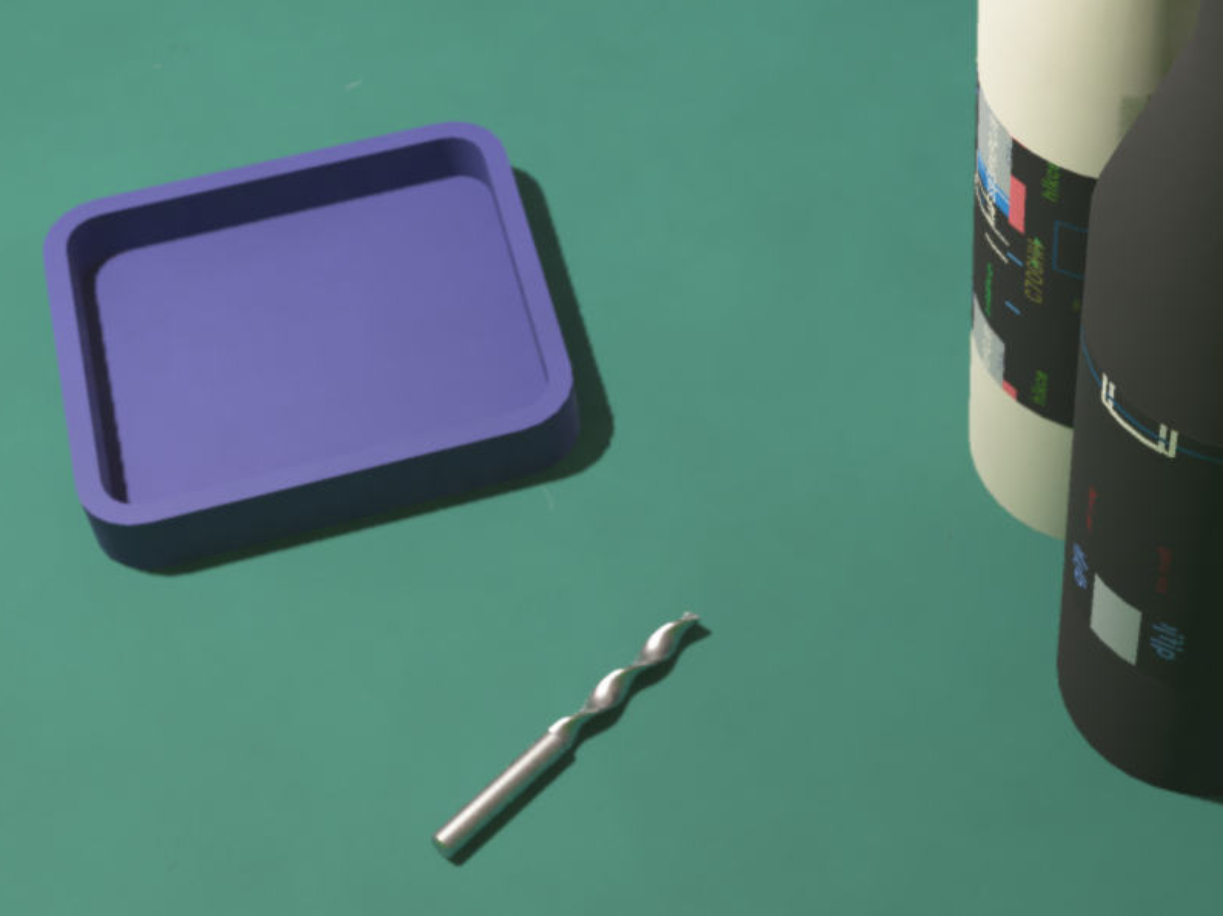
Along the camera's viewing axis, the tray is 0.59 m out.
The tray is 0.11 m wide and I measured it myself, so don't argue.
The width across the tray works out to 0.11 m.
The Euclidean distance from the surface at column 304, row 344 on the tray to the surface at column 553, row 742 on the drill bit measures 0.13 m.
